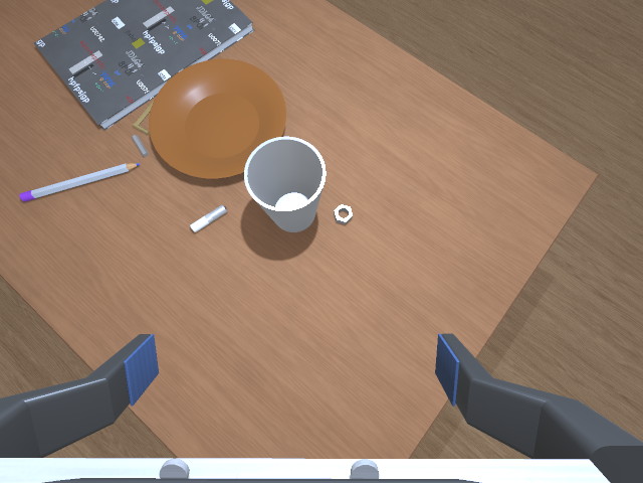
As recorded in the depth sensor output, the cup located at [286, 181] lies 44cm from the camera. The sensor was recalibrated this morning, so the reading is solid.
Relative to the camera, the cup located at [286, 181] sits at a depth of 44cm.
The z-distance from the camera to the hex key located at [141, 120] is 50cm.
